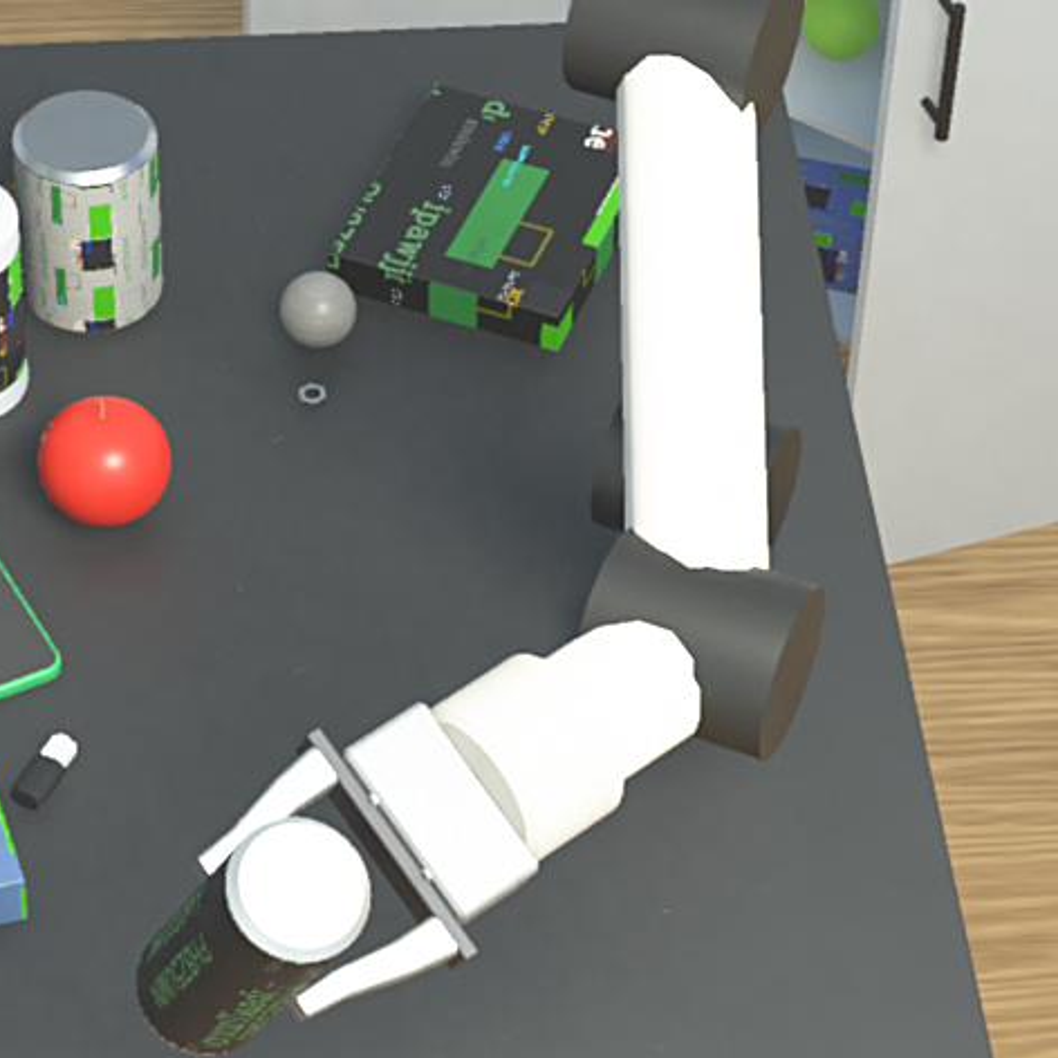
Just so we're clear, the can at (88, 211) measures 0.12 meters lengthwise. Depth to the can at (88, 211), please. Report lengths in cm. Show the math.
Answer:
Actual size ≈ 12.0 cm (as stated)
Edges: (81, 93), (96, 330)
Size in pixels = √((96 − 81)² + (330 − 93)²) = 237 px
Focal length ≈ 4330 px
Distance from the camera = focal length × actual size ÷ size in pixels = 4330 × 12.0 ÷ 237 = 219.2 cm
